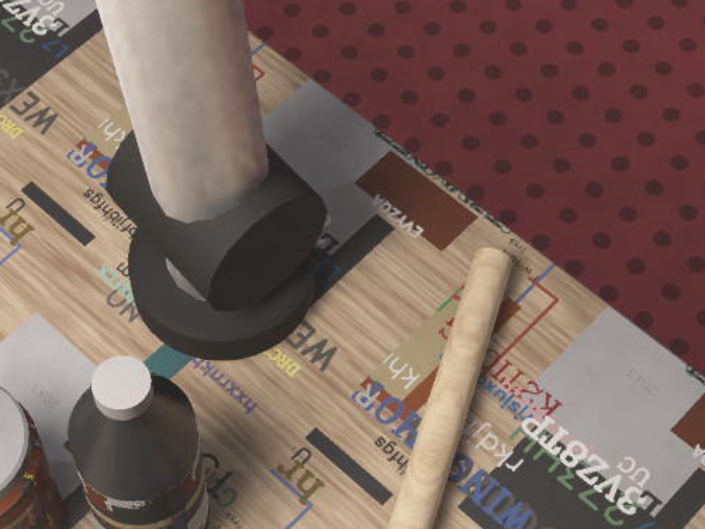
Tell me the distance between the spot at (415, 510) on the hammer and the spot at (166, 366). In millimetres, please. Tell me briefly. About 188 mm apart.
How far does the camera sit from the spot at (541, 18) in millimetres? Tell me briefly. Maybe 2149 mm.
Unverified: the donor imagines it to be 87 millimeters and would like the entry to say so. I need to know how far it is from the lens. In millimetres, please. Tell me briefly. Approximately 2149 mm.
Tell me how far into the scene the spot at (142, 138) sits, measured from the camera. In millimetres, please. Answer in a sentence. Its depth is about 841 mm.
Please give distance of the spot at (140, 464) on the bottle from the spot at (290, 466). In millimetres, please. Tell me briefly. roughly 170 mm
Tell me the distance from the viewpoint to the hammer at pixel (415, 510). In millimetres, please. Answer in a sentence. The depth is 928 mm.
